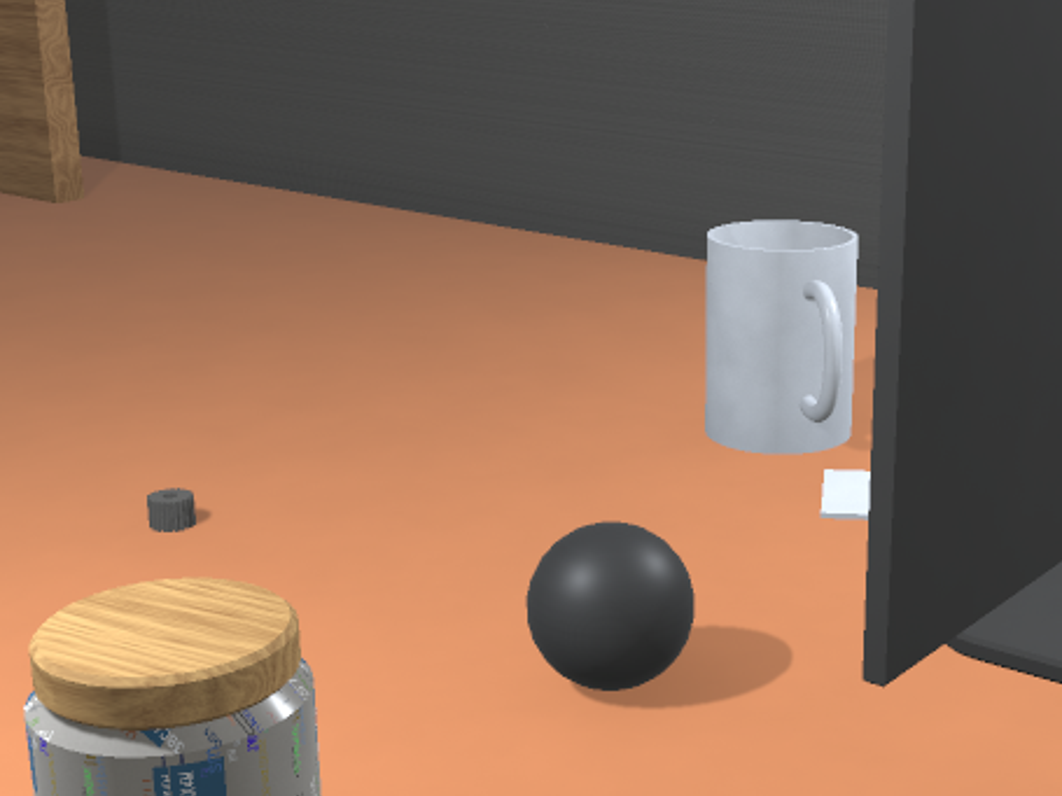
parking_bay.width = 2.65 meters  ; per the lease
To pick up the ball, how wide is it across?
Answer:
0.06 meters
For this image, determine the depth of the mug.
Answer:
0.99 meters
